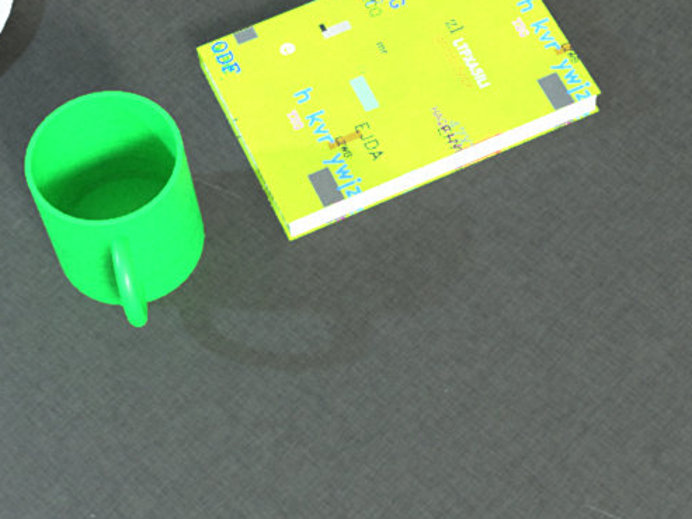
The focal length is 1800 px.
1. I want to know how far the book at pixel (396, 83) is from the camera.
43.1 in
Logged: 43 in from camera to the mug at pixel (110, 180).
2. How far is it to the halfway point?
21.5 in
